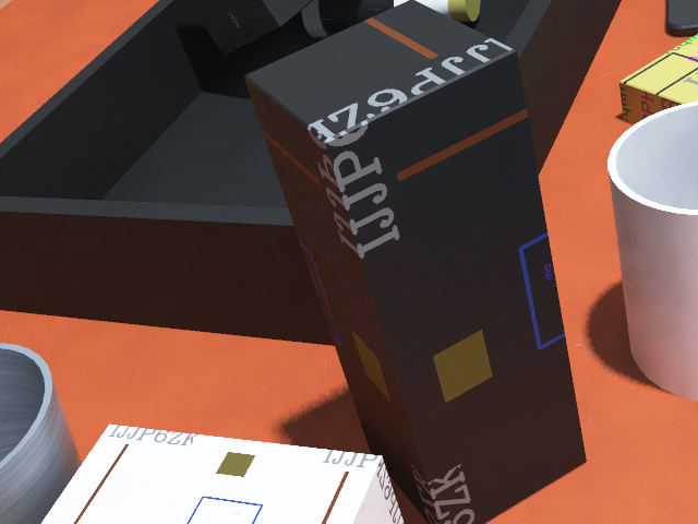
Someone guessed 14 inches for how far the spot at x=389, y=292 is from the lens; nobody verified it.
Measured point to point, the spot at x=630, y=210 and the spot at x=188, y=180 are 14.2 inches apart.
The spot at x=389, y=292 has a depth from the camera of 13.9 inches.
